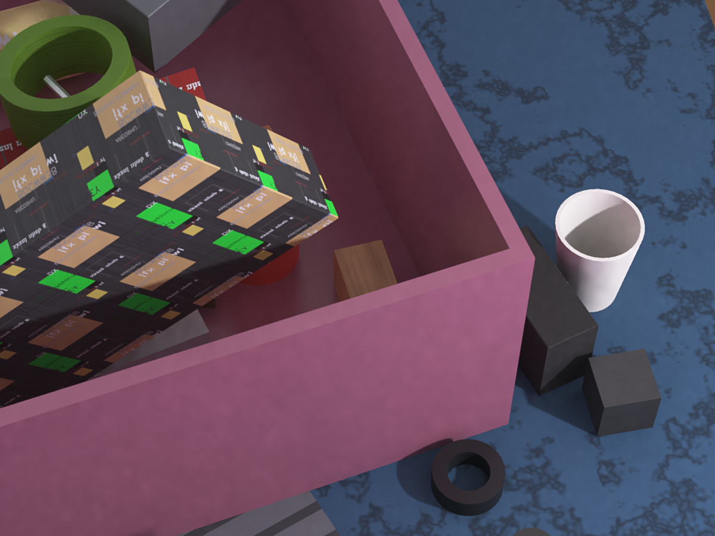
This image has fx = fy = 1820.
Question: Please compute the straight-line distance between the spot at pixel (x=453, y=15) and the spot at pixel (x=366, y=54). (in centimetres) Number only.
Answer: 23.2

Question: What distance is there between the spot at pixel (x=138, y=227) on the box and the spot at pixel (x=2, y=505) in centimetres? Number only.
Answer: 20.6

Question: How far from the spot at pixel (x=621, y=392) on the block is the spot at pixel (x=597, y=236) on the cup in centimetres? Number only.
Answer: 14.8

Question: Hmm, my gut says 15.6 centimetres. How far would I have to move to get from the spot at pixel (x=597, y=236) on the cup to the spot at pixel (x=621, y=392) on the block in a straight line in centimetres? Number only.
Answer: 14.8

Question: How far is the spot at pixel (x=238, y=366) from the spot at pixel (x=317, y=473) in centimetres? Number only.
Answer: 18.8

